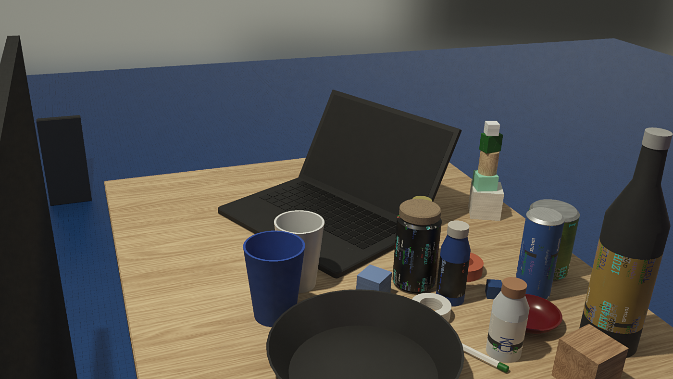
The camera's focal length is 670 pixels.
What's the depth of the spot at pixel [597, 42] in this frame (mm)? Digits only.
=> 6342
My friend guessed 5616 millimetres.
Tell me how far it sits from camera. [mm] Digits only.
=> 6342
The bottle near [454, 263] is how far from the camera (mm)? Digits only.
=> 943
